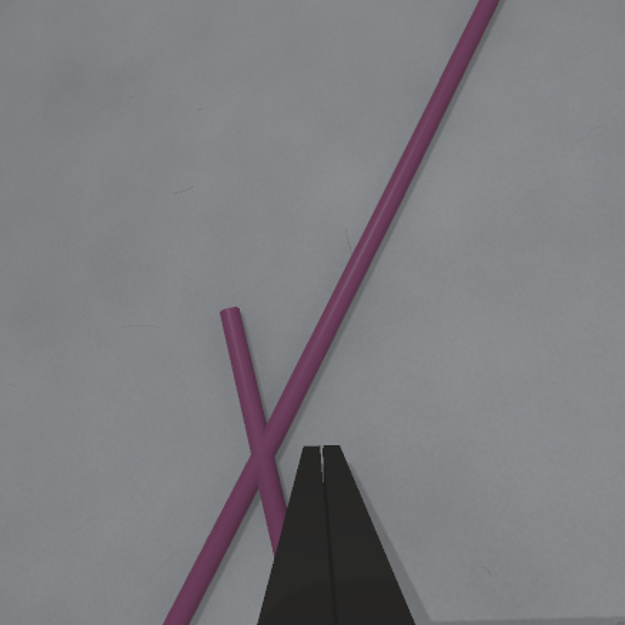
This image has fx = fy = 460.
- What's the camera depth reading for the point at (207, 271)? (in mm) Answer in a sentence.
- Seen from the camera, the point at (207, 271) lies at a depth of 121 mm.
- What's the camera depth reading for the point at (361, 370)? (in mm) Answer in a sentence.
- The depth at the point at (361, 370) is 109 mm.
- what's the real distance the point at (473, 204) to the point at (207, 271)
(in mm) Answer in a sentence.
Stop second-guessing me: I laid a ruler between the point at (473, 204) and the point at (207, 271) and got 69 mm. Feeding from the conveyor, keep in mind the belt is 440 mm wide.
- A straight line from the point at (473, 204) to the point at (207, 271) would be 69 mm long.
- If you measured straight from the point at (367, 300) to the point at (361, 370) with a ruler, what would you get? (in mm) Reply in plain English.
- Straight-line distance, the point at (367, 300) to the point at (361, 370): 17 mm.
